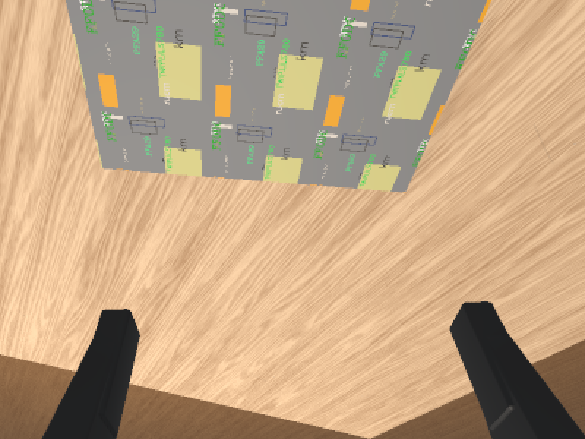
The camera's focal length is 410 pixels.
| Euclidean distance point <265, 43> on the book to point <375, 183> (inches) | 4.8 |
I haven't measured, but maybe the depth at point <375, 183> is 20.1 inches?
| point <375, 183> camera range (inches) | 11.4 |
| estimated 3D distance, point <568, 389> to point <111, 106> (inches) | 97.8 |
